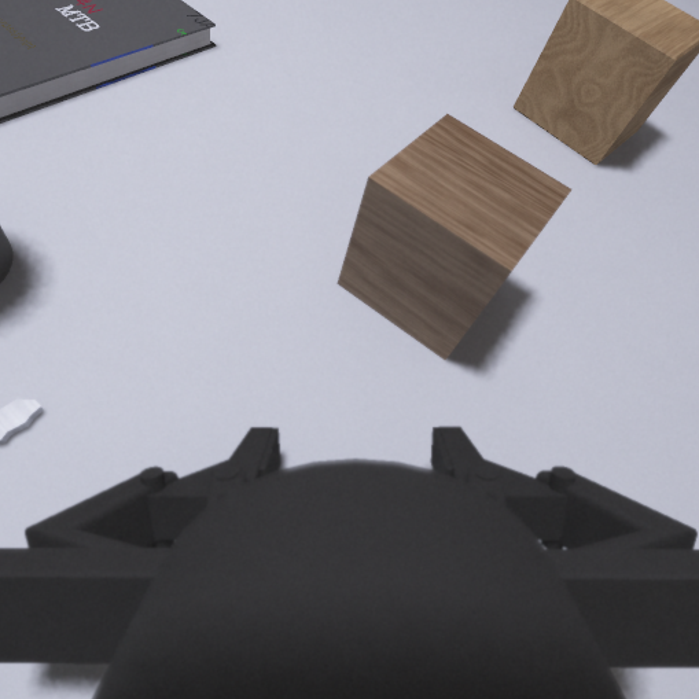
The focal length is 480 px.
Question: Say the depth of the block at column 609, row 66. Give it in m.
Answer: 0.214 m.

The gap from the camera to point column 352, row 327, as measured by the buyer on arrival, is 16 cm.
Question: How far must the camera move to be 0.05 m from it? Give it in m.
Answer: 0.11 m.

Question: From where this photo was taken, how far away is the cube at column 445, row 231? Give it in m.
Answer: 0.127 m.

